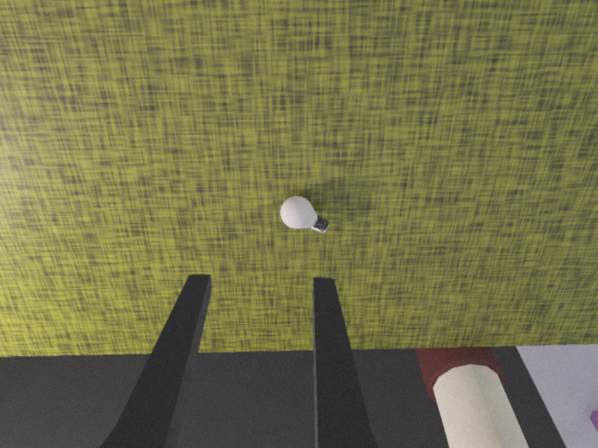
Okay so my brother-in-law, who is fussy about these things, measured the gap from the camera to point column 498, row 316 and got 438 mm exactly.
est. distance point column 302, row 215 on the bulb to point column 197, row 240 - 90 mm
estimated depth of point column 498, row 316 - 438 mm
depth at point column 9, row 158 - 343 mm
